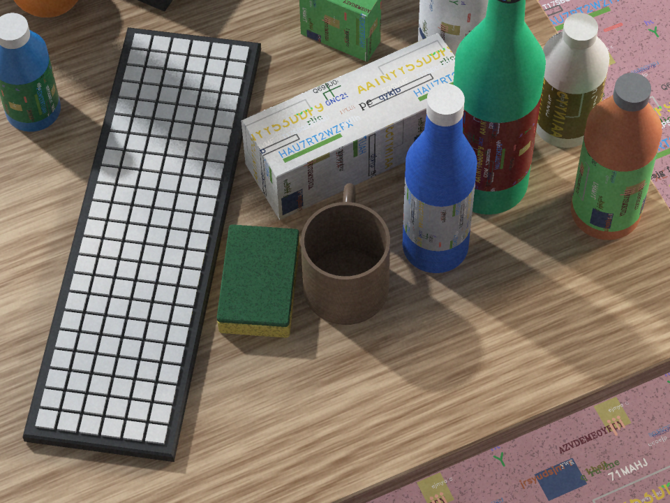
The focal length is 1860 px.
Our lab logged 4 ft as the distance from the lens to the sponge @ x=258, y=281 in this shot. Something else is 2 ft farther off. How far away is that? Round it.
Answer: 6 ft
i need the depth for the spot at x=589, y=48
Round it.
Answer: about 4 ft
